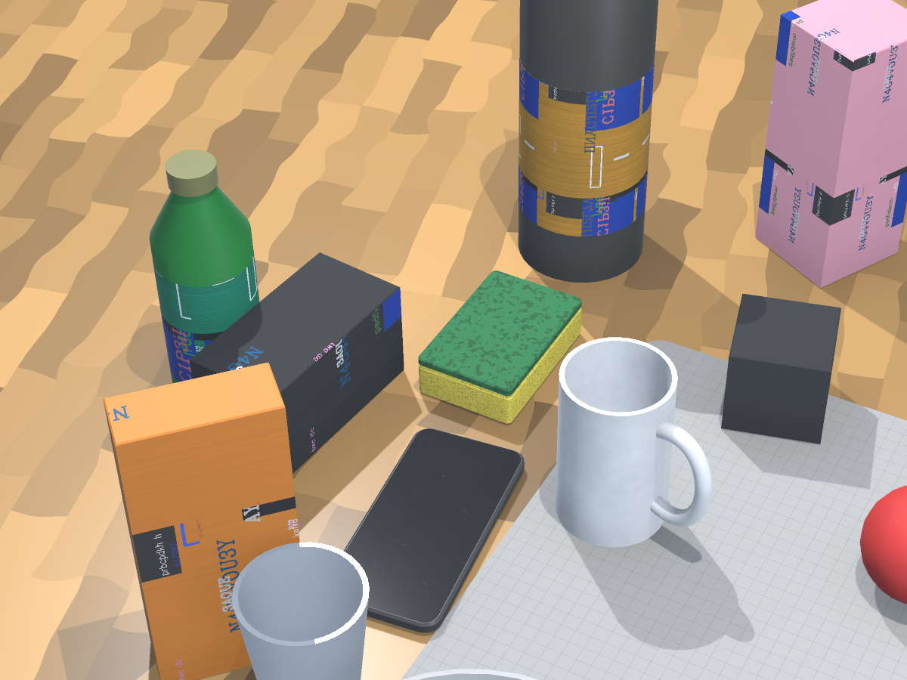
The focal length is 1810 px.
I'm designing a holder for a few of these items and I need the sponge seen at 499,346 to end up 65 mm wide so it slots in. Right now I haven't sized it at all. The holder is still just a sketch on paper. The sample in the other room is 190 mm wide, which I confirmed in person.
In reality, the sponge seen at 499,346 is 73 mm wide.
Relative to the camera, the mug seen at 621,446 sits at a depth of 1002 mm.
